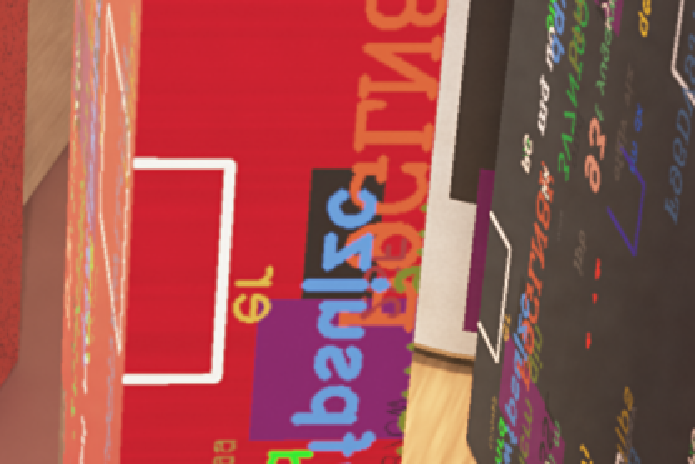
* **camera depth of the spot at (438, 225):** 59 cm.
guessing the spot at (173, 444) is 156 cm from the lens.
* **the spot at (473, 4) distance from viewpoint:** 57 cm.
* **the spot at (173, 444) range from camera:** 39 cm.
